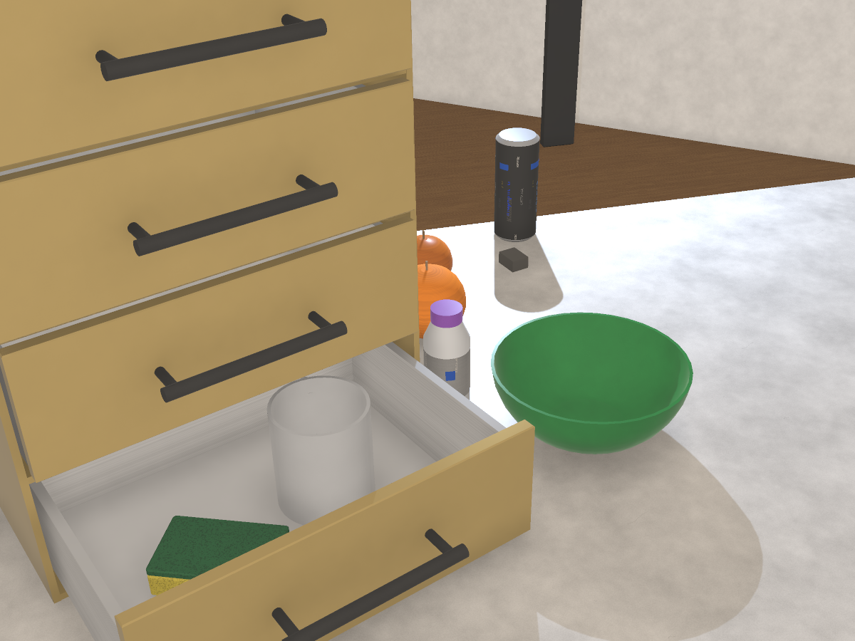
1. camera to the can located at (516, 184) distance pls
around 49.3 in
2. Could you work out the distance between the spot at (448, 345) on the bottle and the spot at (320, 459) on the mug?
around 7.7 in
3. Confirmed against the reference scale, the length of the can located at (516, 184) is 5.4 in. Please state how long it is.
5.4 in
